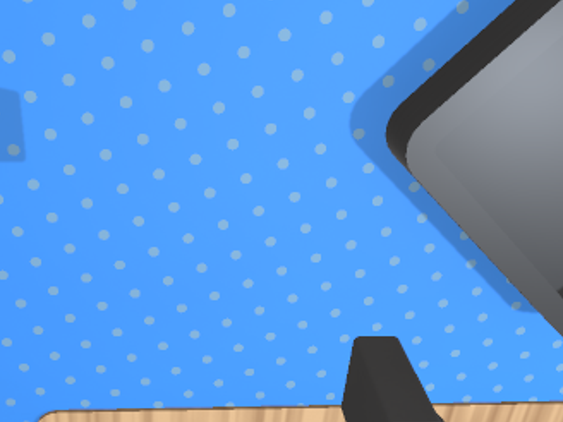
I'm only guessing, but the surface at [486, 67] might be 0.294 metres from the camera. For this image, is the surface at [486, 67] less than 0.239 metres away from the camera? Yes.
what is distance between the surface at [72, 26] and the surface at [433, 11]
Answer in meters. Approx. 0.095 metres.
